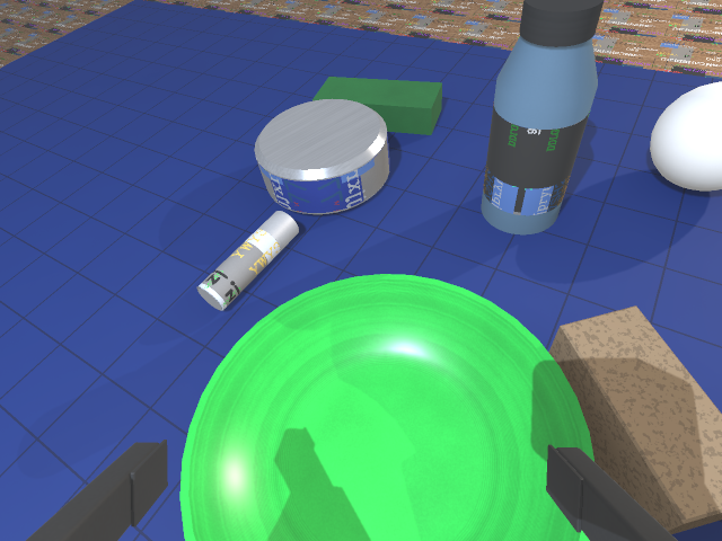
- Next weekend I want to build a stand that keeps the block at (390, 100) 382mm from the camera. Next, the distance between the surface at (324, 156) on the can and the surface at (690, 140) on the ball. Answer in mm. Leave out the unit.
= 193
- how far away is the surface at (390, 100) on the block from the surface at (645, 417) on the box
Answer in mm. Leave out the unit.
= 253
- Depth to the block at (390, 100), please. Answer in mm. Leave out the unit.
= 317
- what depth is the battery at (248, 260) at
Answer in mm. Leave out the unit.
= 240
